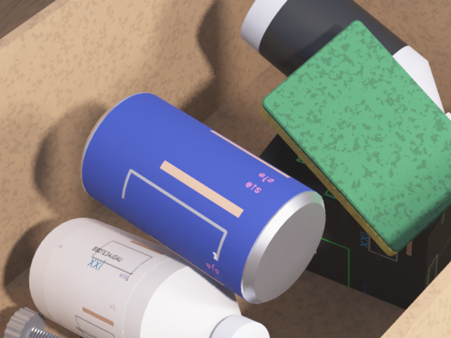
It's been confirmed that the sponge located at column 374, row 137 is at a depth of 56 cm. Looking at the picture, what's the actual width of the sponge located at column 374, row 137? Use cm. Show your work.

Depth ≈ 56.0 cm (from the question)
Edges: (322, 183), (424, 91)
Span in pixels = √((424 − 322)² + (183 − 91)²) = 137 px
Focal length ≈ 1220 px
True span = depth × span in pixels ÷ focal length = 56.0 × 137 ÷ 1220 = 6.3 cm
